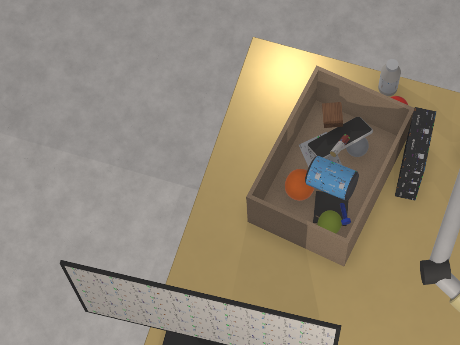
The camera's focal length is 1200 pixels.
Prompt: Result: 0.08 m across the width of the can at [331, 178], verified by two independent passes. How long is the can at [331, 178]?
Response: 0.13 m

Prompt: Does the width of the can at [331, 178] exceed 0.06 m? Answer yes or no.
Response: yes

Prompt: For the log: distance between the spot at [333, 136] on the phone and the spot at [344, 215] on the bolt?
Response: 0.22 m

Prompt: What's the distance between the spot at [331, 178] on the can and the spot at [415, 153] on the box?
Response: 0.22 m

